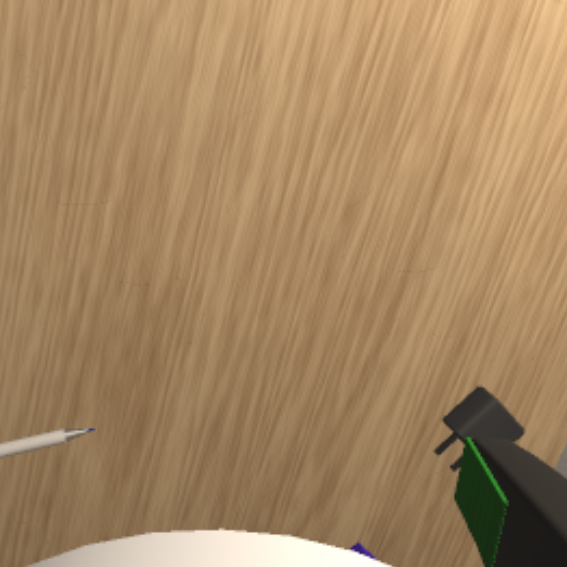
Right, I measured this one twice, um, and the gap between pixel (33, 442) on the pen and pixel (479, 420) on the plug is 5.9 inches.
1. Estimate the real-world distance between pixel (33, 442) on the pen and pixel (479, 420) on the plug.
5.9 inches
